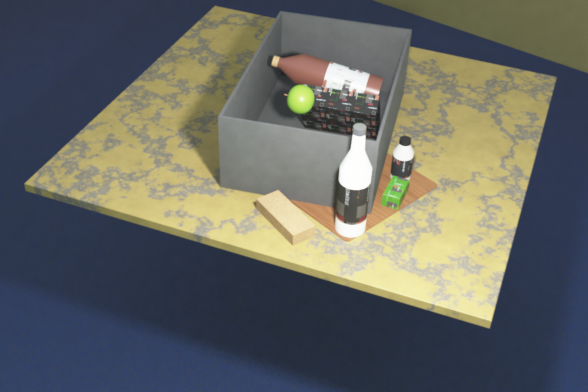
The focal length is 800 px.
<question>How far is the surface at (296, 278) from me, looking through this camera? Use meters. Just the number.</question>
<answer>3.03</answer>
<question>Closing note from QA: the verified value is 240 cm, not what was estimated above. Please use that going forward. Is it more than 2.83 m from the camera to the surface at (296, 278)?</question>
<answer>No</answer>
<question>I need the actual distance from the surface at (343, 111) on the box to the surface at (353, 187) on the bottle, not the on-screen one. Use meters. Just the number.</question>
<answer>0.29</answer>
